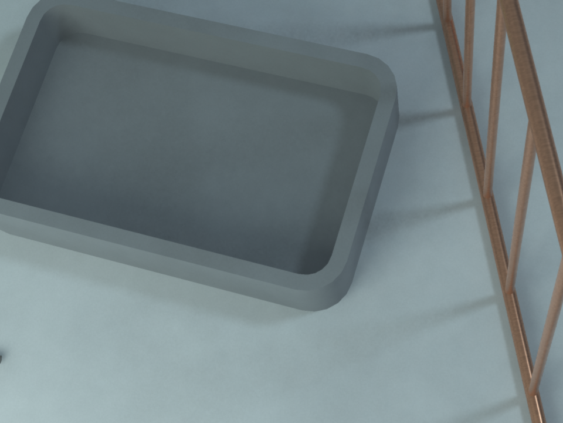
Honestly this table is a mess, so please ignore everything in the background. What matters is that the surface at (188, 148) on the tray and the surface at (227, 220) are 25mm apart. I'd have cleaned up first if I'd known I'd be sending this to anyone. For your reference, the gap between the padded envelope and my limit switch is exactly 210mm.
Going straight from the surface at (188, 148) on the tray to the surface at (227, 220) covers 25mm.
